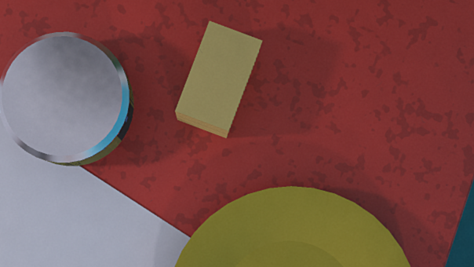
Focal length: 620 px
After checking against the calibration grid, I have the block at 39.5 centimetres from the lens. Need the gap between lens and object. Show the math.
Distance = 39.5 cm (your figure)
There's nothing to calculate: the depth is 39.5 cm.
